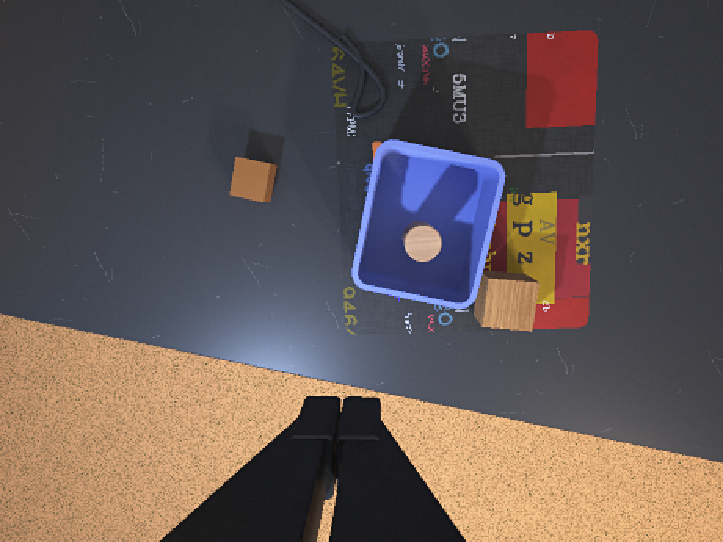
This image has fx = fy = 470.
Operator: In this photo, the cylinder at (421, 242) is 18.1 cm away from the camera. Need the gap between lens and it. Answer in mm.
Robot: 181
